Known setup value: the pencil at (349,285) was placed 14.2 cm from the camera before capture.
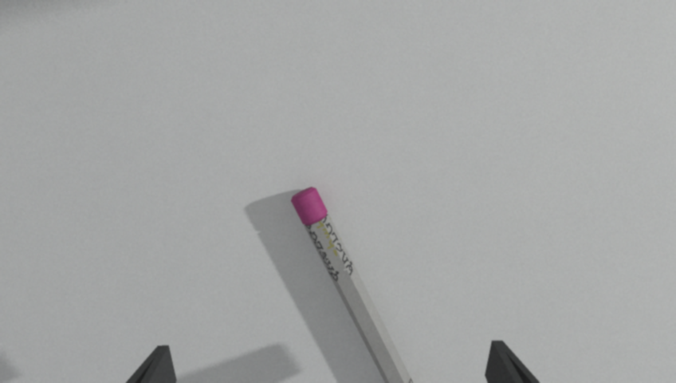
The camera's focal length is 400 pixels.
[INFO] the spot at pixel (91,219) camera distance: 14.9 cm.
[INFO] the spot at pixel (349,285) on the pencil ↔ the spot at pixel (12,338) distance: 13.7 cm.
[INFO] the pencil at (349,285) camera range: 14.2 cm.
